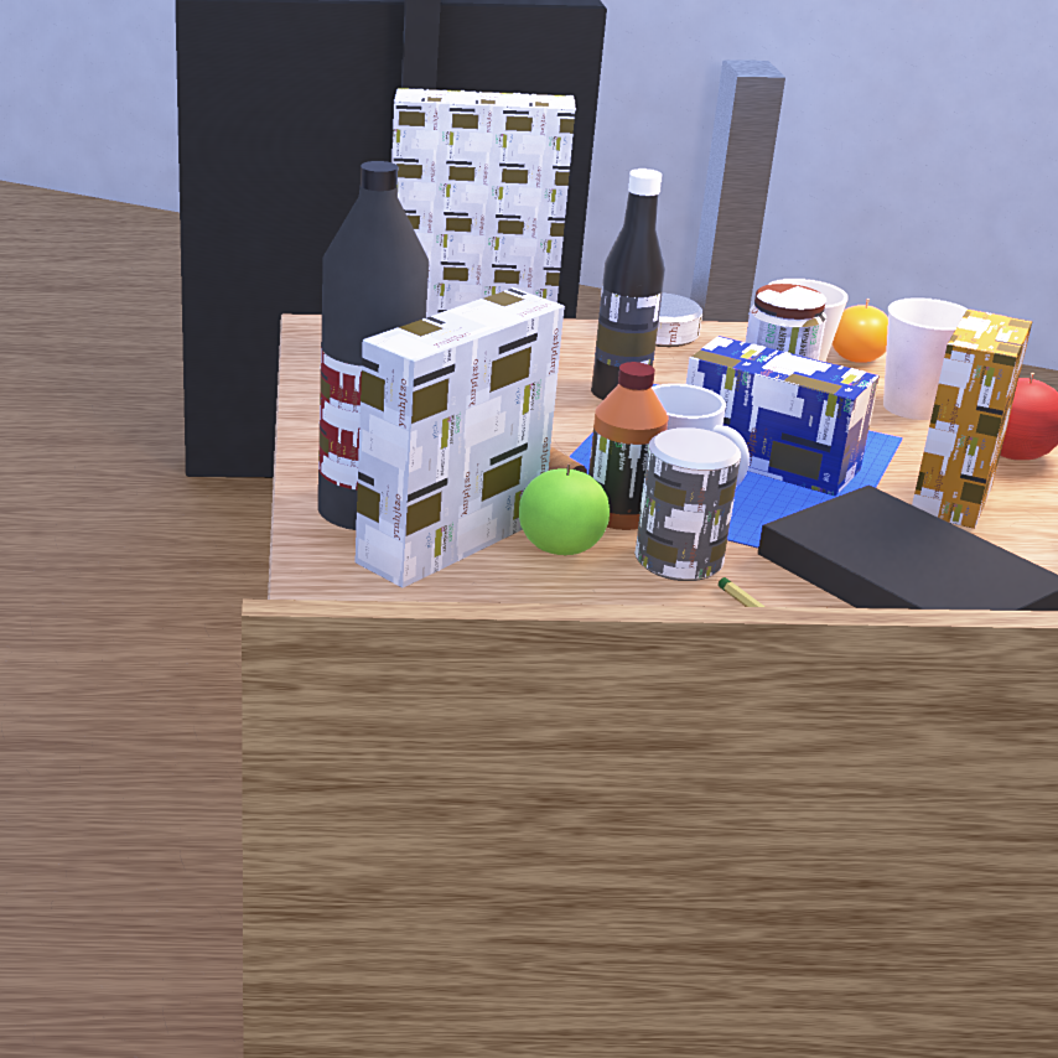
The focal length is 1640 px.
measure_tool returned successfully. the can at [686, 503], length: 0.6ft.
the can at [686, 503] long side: 0.6ft
